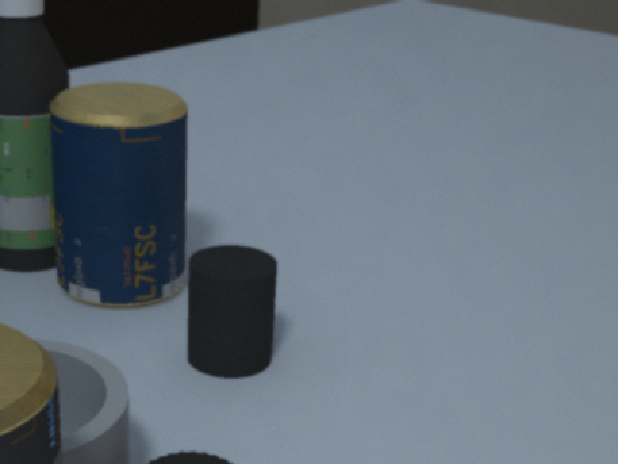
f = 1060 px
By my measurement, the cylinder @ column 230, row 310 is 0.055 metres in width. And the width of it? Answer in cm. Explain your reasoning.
True size = 5.5 cm (as stated)
Answer: 5.5 cm
